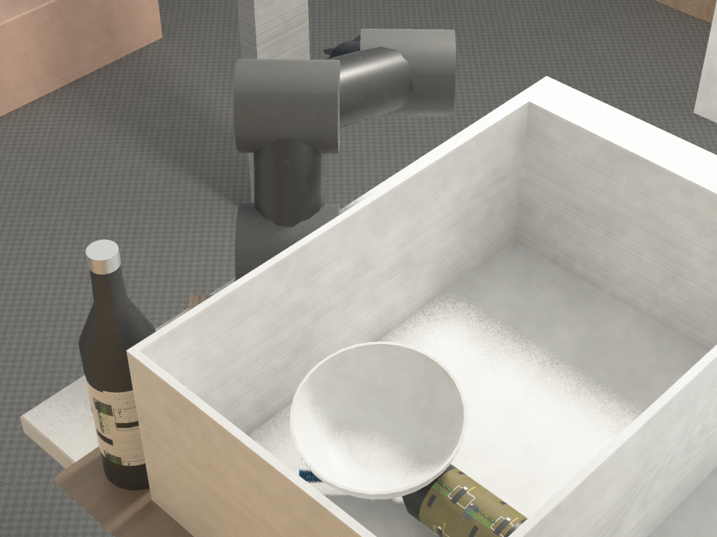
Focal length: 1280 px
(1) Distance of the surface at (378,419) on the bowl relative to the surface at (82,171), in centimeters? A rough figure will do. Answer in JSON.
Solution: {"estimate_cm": 193}
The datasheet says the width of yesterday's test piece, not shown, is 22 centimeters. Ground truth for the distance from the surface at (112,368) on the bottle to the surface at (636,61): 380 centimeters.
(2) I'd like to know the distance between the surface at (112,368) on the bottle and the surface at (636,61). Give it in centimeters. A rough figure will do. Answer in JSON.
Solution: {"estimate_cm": 380}
